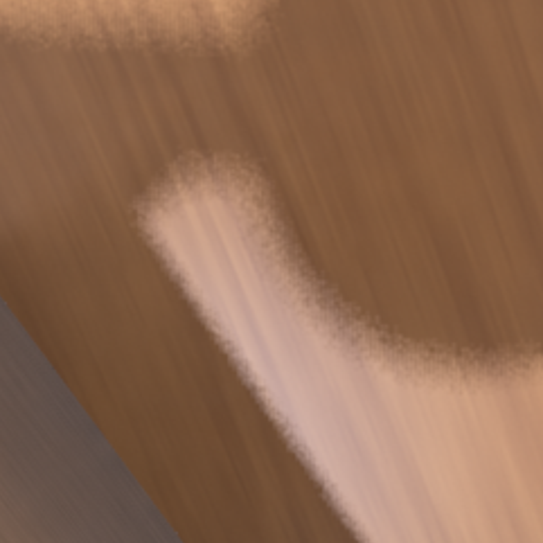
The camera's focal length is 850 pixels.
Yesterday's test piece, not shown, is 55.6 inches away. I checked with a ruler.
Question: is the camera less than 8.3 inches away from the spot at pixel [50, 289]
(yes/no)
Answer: yes

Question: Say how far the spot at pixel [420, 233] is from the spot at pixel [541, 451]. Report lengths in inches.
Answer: Taking depth into account, the spot at pixel [420, 233] and the spot at pixel [541, 451] are 1.8 inches apart.

